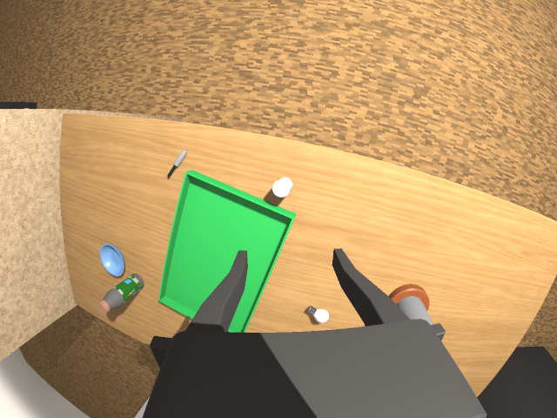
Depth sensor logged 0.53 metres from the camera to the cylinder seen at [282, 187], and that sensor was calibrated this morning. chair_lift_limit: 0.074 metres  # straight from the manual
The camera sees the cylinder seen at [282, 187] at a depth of 0.53 metres.
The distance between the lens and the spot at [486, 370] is 0.602 metres.
